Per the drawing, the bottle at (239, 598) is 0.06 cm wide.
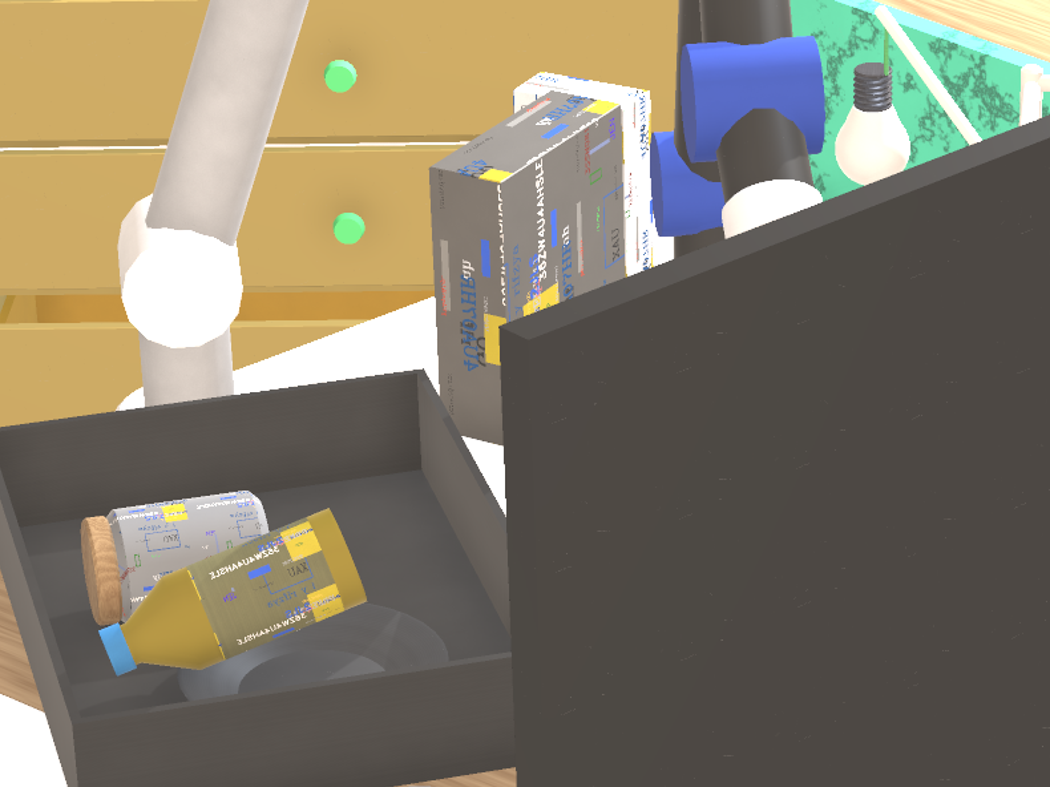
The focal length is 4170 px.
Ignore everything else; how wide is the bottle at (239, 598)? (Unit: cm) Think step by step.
0.06 cm can't be right, so I'll go by the picture.
Distance ≈ 252.2 cm
Opposite edges: (210, 558), (247, 649)
Span in the image = √((247 - 210)² + (649 - 558)²) = 98 px
Physical span = distance · span in the image / focal length = 252.2 · 98 / 4170 = 5.9 cm
